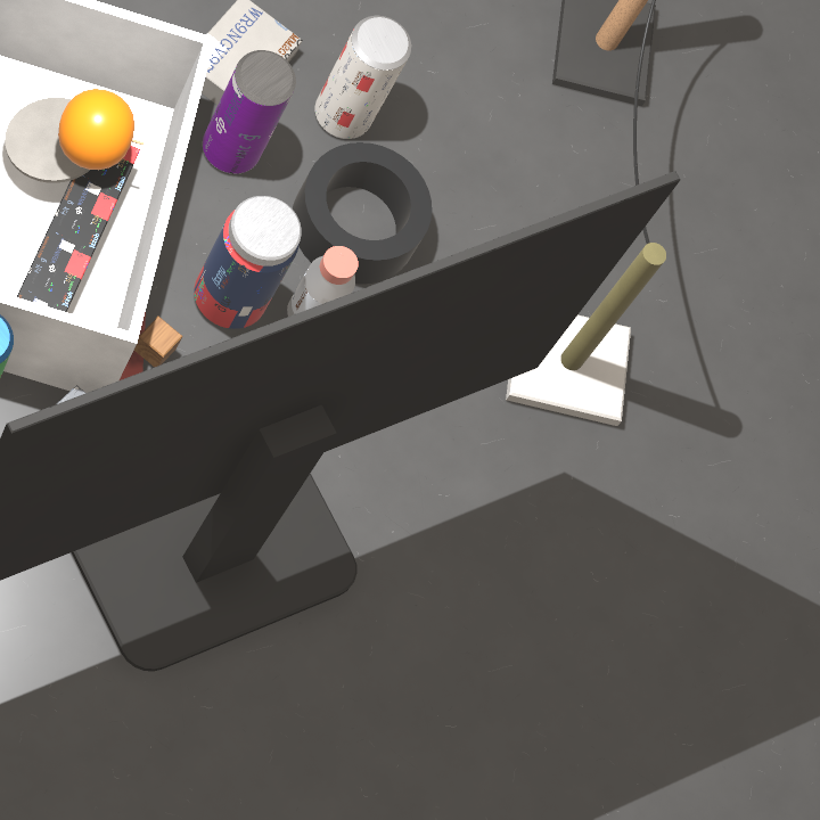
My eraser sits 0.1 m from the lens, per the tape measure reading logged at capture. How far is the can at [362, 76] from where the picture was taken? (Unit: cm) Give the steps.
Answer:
True size: about 5.1 cm
Edges: (336, 63), (389, 91)
Size in the image = sqrt((389 - 336)^2 + (91 - 63)^2) = 60 px
Focal length: about 3320 px
Depth = focal length * true size / size in the image = 3320 * 5.1 / 60 = 282.2 cm
